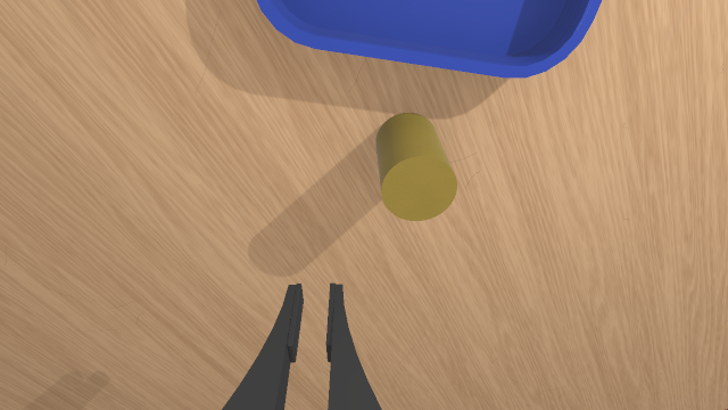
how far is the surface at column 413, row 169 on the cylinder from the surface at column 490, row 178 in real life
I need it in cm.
Around 8.1 cm.
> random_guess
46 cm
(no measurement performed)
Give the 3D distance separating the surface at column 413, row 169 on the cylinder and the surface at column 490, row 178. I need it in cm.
Around 8.1 cm.
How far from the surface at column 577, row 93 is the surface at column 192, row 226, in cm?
Around 22.9 cm.
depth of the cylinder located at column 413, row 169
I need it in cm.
Around 17.3 cm.
